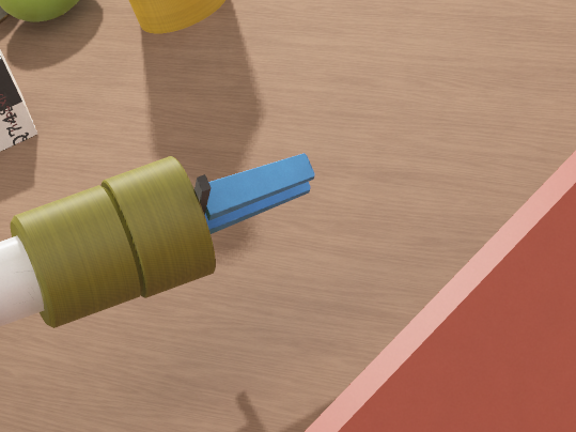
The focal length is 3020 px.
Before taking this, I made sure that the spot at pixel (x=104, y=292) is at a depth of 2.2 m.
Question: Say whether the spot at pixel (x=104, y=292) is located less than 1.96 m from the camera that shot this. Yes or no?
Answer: No.

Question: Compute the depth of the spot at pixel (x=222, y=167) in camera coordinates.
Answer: That's 2.57 m.

